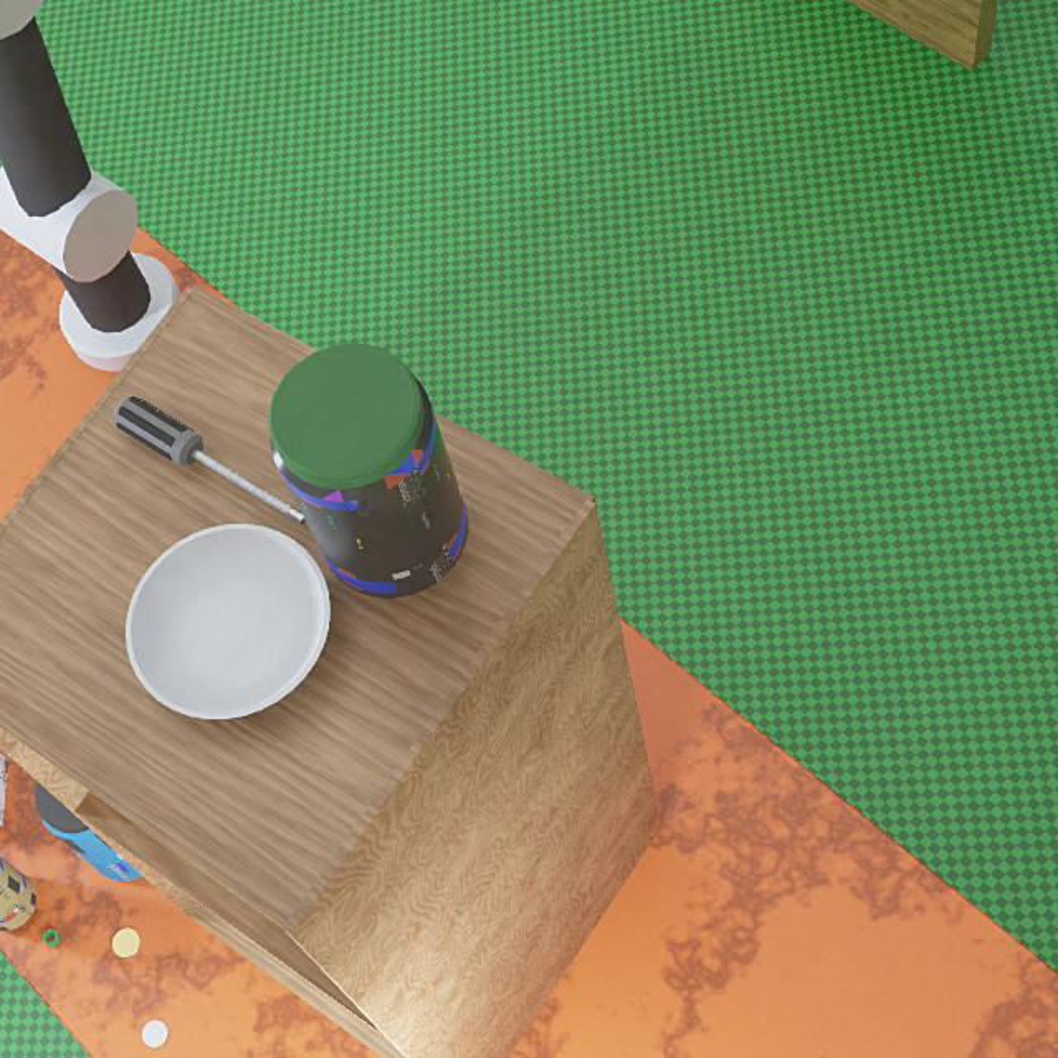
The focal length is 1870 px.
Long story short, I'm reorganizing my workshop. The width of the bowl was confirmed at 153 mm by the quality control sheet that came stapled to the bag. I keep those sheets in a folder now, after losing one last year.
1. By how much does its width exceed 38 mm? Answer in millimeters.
115 mm
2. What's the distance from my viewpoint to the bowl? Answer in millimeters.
1404 mm
